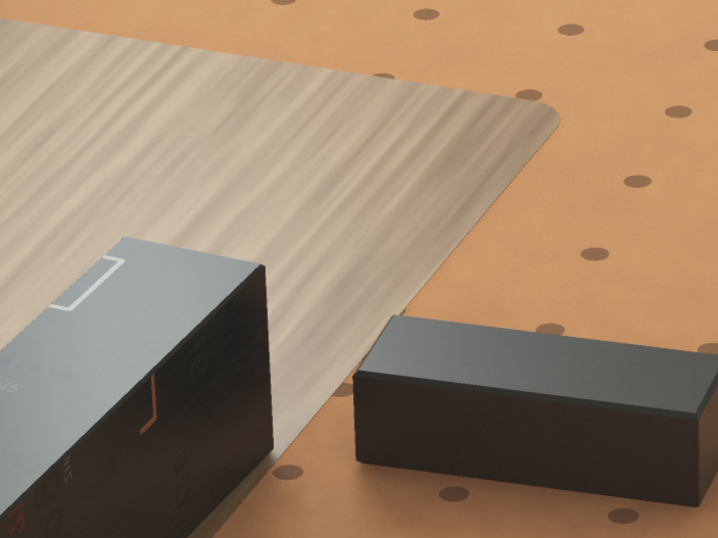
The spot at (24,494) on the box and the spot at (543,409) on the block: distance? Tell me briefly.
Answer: approx 0.14 m
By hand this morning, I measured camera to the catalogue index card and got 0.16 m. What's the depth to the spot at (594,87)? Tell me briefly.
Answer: Roughly 1.55 m from the viewpoint.
